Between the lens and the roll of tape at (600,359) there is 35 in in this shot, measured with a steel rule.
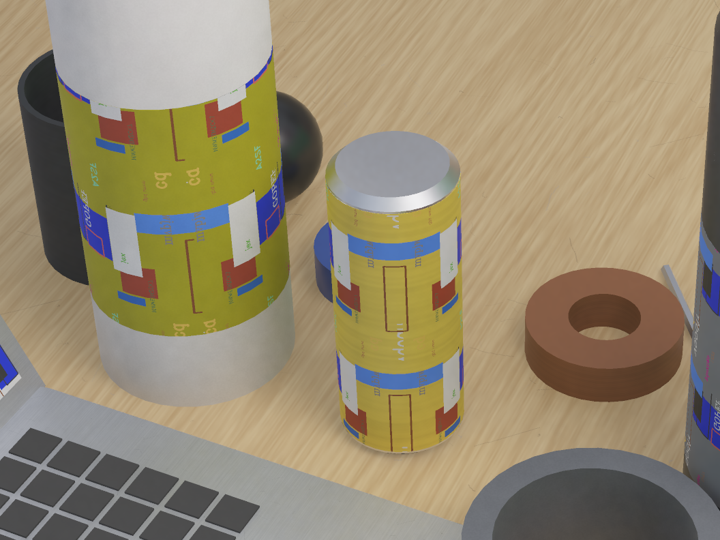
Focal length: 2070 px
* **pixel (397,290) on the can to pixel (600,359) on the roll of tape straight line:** 4.7 in
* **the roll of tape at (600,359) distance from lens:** 35 in
